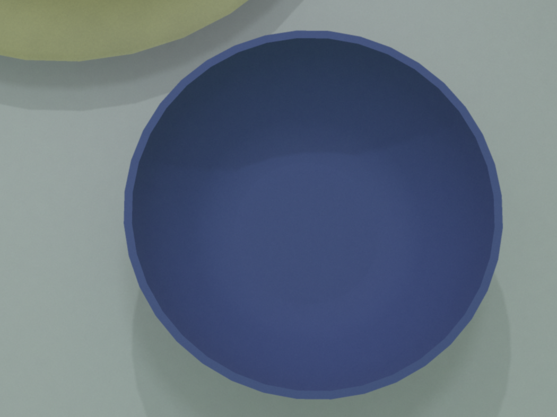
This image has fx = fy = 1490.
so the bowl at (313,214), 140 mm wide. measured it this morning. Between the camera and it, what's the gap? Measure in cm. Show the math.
Physical size ≈ 14.0 cm (your figure)
Opposite edges: (124, 215), (502, 215)
Apparent size = 502 - 124 = 378 px
Distance from the camera = focal length × physical size / apparent size = 1490 × 14.0 / 378 = 55.2 cm
